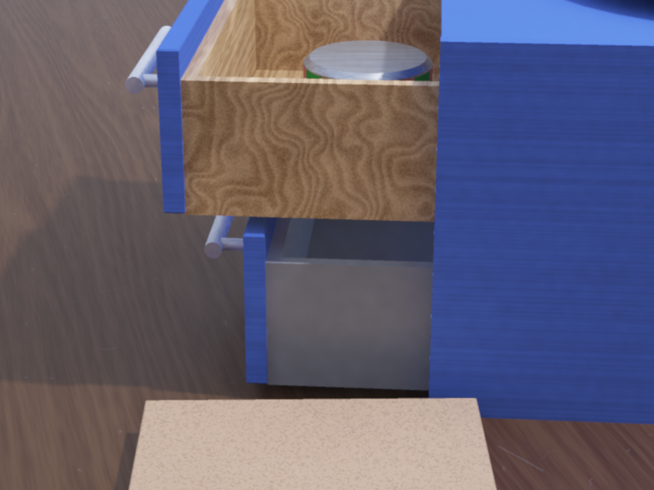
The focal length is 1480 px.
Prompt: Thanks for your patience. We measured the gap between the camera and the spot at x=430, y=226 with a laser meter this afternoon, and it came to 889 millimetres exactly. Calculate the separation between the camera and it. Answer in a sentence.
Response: Seen from the camera, the spot at x=430, y=226 lies at a depth of 889 millimetres.

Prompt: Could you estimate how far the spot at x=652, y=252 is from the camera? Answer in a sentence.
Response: The camera sees the spot at x=652, y=252 at a depth of 660 millimetres.

